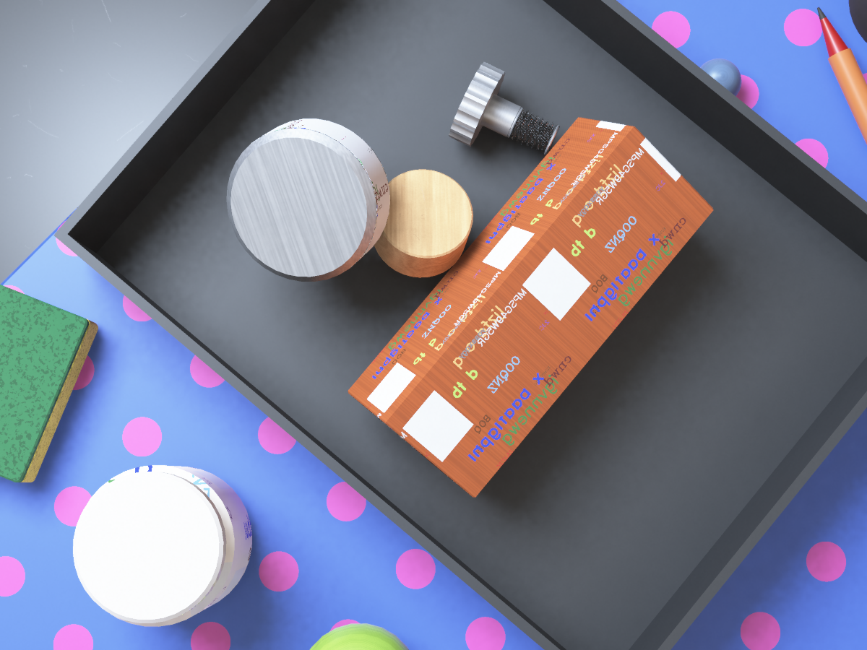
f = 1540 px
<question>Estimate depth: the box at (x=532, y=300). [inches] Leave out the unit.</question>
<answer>32.5</answer>
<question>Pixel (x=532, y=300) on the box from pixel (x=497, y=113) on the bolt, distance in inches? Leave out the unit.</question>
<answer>5</answer>
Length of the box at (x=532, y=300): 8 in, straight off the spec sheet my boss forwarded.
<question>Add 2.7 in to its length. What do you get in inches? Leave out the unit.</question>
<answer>10.7</answer>
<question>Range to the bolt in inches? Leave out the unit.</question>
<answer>34.2</answer>
